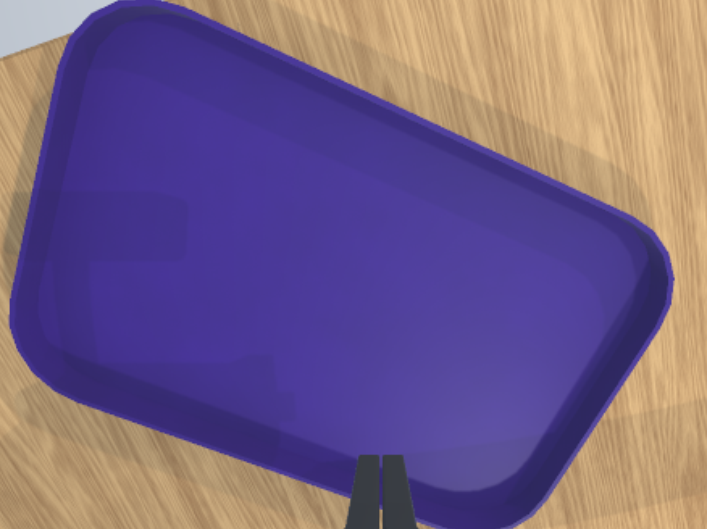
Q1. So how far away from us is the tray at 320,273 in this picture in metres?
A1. About 0.269 m

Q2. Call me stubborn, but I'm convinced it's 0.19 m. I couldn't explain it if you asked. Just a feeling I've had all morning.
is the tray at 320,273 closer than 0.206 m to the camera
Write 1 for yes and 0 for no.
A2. 0

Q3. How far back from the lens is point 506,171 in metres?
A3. About 0.25 m

